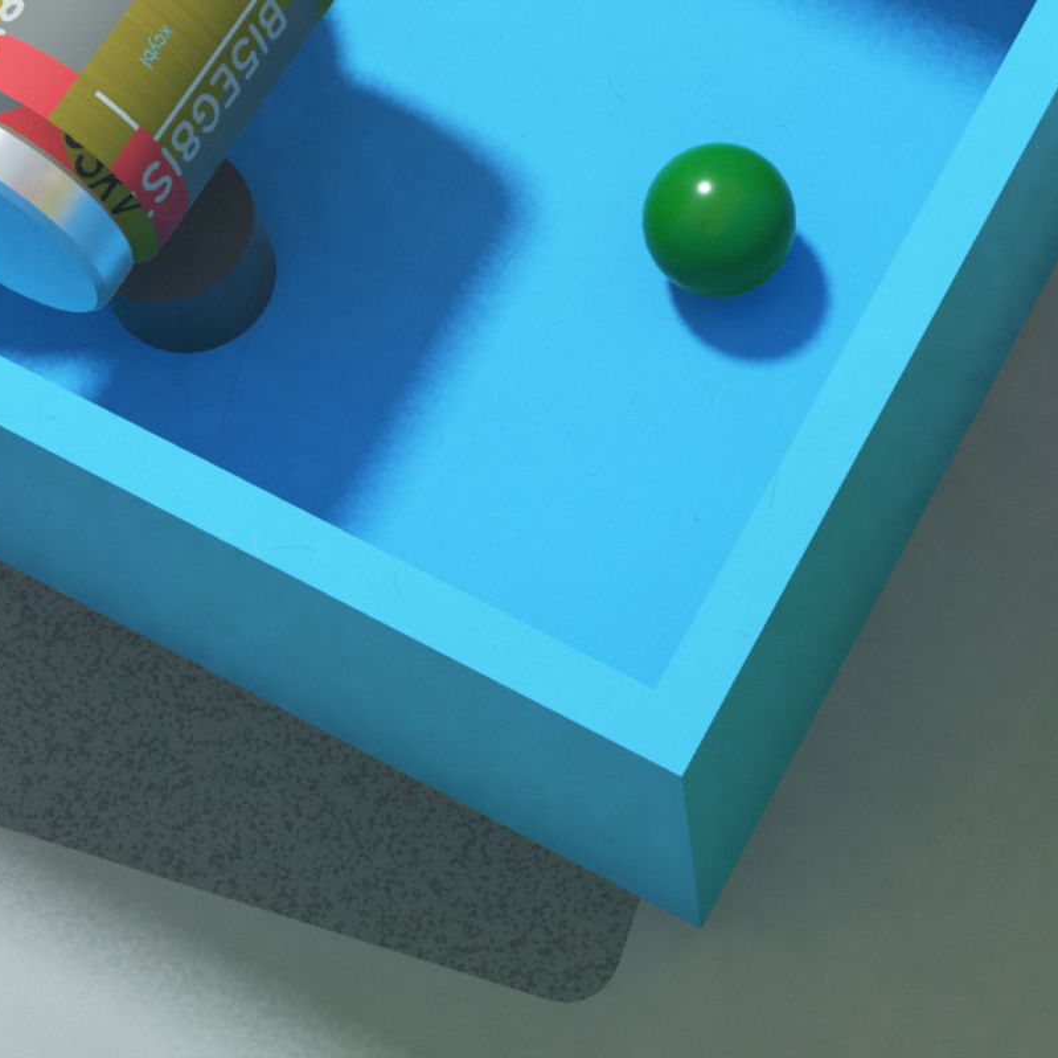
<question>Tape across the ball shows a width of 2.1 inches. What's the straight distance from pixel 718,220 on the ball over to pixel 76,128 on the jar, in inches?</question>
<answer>8.9</answer>
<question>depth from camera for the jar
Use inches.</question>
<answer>31</answer>
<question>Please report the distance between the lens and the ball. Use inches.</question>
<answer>35.3</answer>
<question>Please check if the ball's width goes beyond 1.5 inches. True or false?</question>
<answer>True</answer>
